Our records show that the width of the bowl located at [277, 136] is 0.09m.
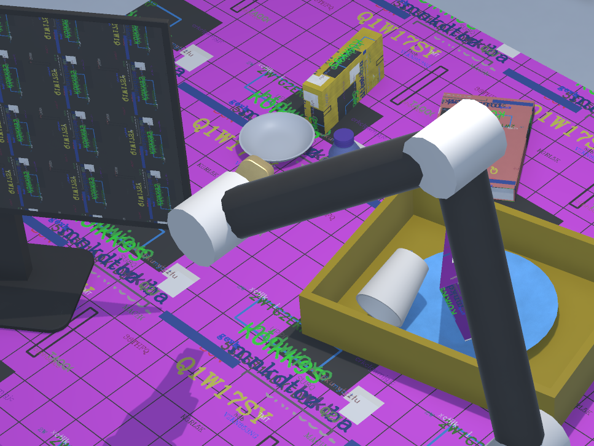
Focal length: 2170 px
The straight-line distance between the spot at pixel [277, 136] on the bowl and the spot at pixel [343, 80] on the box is 0.11m.
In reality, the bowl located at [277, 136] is 0.09m wide.
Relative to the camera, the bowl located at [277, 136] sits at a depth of 2.61m.
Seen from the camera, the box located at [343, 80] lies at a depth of 2.61m.
